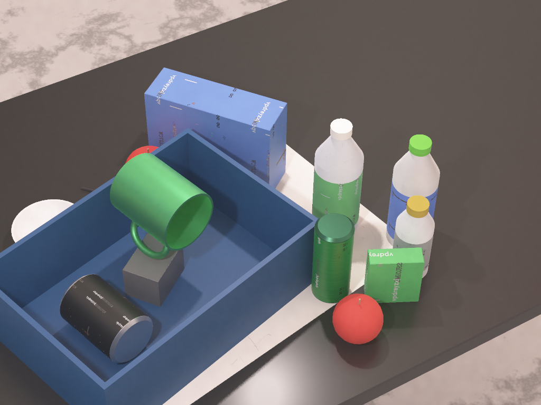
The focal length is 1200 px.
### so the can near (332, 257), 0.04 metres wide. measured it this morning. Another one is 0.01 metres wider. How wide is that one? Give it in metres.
0.05 metres

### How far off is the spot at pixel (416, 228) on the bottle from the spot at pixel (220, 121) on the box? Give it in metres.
0.25 metres

